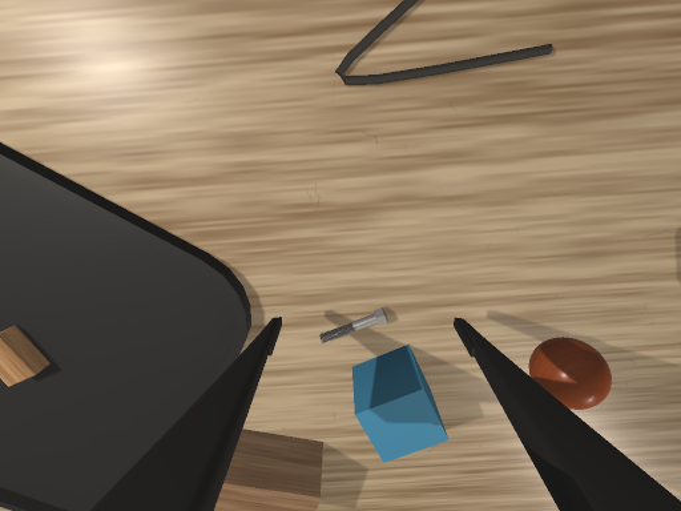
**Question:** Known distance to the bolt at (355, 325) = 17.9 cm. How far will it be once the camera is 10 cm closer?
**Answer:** 7.9 cm.

